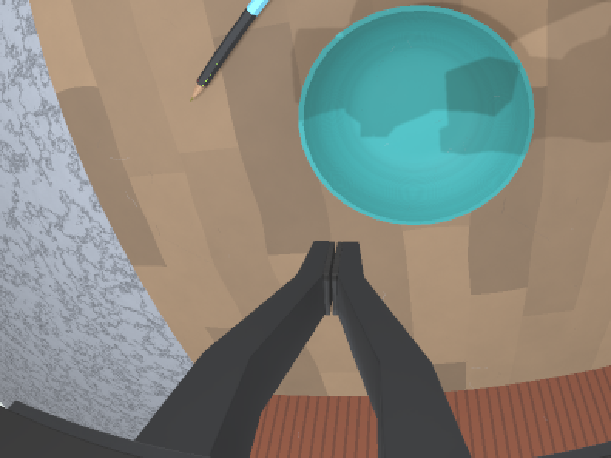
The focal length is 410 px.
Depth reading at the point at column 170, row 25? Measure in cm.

23.5 cm.

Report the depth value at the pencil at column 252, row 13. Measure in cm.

21.5 cm.

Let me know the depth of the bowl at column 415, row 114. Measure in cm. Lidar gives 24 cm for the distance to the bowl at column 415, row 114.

24 cm.

